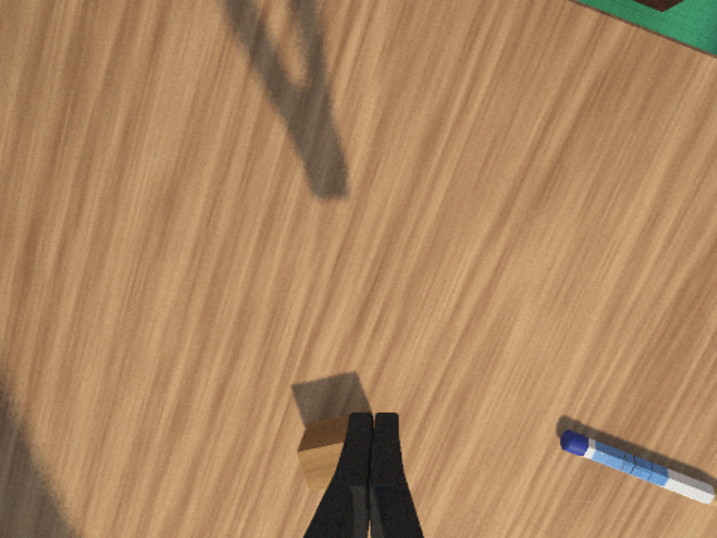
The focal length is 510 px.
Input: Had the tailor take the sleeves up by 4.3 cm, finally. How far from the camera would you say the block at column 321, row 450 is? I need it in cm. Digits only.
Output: 25.2
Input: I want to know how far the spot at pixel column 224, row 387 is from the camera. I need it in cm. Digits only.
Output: 28
